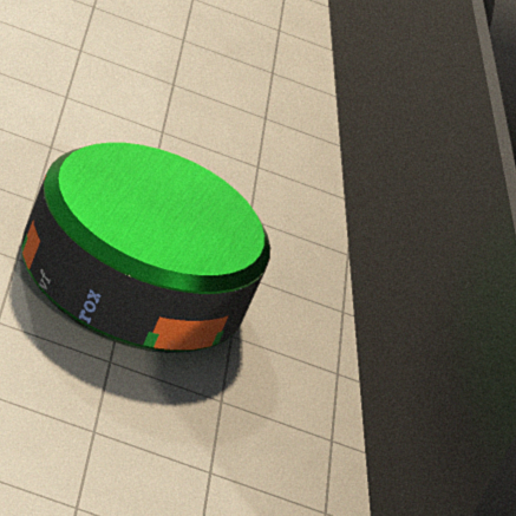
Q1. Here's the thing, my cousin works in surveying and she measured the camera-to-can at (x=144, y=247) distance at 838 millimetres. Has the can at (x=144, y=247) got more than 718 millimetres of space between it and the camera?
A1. Yes

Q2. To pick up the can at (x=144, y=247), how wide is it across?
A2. 84 millimetres

